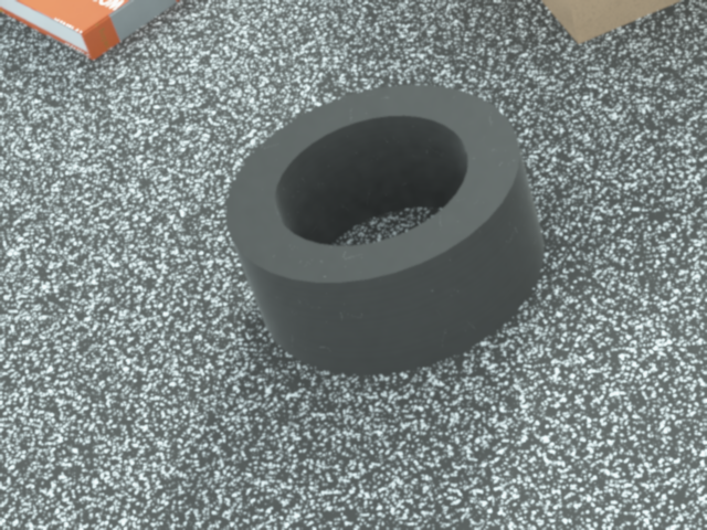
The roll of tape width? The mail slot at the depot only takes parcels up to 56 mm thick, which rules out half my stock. about 112 mm
